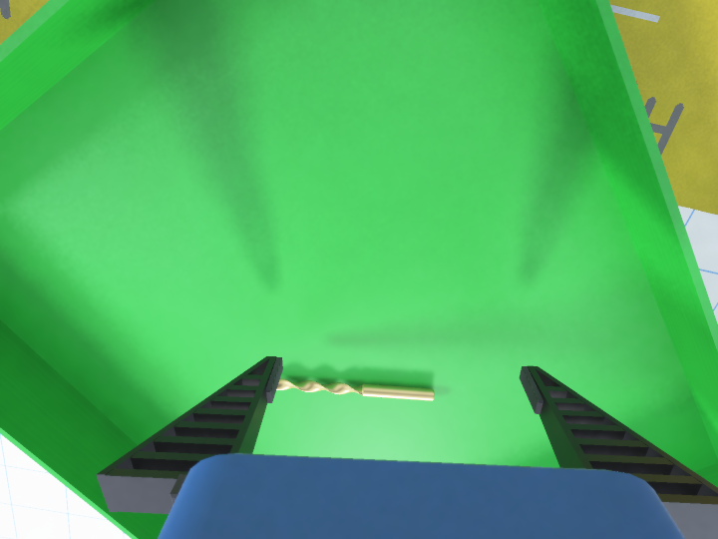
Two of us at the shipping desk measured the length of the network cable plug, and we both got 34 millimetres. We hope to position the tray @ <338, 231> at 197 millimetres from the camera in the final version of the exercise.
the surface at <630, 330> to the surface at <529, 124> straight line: 85 millimetres
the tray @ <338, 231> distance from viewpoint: 142 millimetres
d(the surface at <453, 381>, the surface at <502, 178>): 79 millimetres
